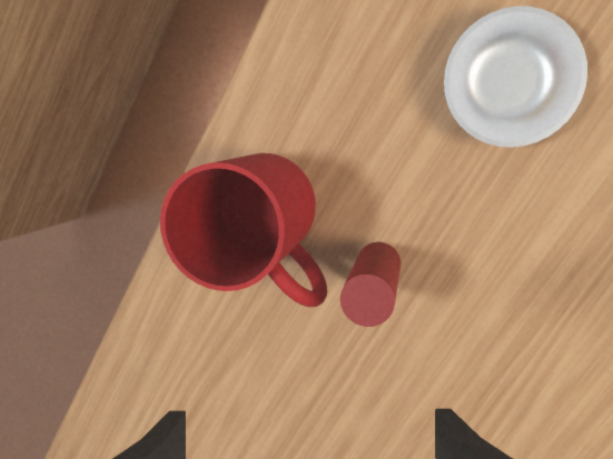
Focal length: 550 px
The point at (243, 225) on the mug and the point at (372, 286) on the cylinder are 12.7 centimeters apart.
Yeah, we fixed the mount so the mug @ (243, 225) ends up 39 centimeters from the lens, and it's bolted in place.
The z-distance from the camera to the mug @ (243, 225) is 39 centimeters.
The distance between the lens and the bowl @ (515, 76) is 33.4 centimeters.
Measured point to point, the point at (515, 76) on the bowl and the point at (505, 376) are 20.1 centimeters apart.
